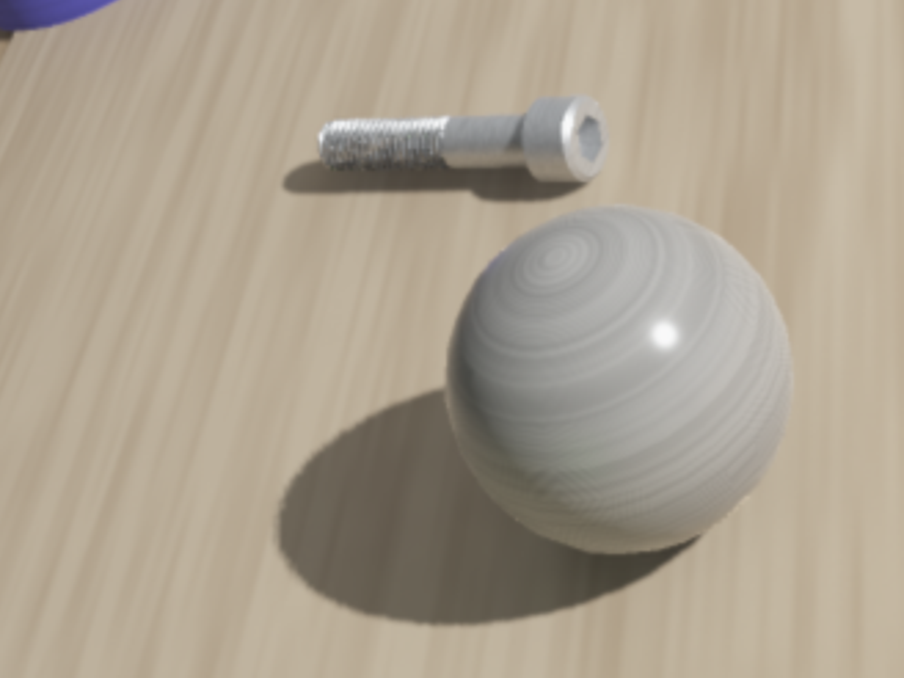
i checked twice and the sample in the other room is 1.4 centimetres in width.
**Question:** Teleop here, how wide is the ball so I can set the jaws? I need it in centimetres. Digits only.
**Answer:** 3.8

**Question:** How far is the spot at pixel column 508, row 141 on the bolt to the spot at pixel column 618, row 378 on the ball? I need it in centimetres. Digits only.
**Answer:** 8.8

